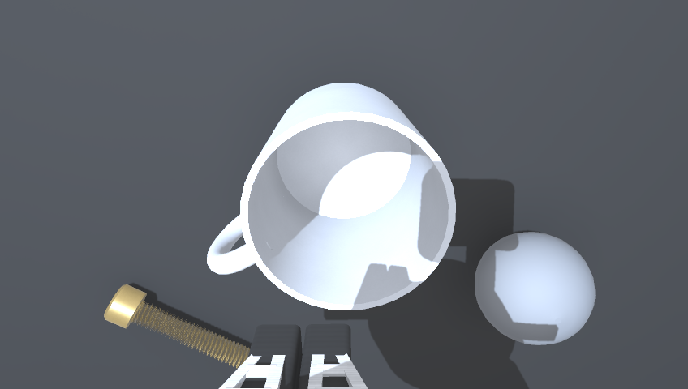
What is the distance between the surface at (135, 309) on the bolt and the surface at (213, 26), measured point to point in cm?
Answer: 18.1 centimetres
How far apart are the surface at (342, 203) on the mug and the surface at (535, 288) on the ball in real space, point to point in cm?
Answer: 11.9 centimetres
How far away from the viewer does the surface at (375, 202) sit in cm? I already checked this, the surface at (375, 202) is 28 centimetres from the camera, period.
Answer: 28 centimetres
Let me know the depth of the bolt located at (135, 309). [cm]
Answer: 28.3 centimetres
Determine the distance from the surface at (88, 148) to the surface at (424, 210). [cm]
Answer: 20.4 centimetres
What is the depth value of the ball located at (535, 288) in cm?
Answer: 23.8 centimetres
